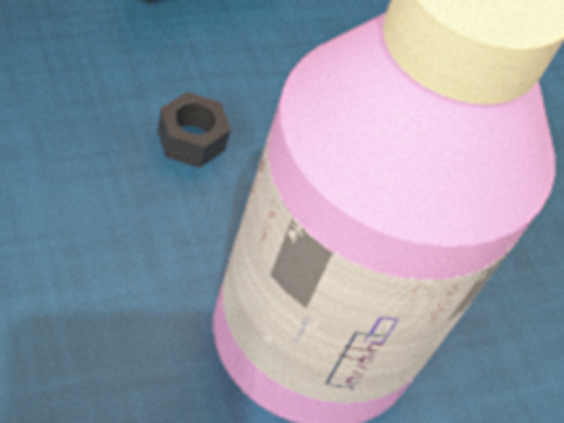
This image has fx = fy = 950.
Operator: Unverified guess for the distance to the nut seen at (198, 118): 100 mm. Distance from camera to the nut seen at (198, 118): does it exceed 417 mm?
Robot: No
